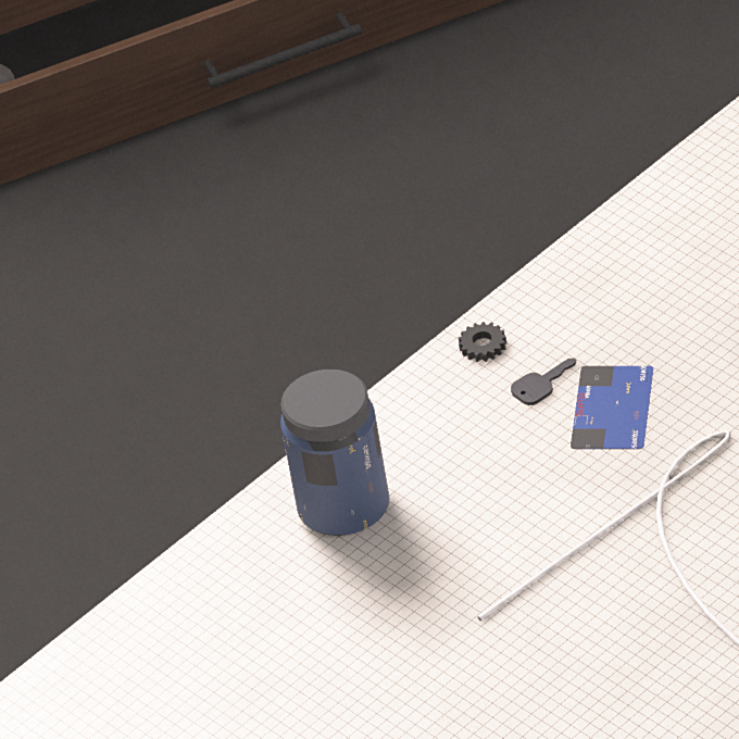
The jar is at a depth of 3.93m.
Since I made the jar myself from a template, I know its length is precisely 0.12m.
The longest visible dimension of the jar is 0.12m.
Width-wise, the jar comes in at 0.07m.
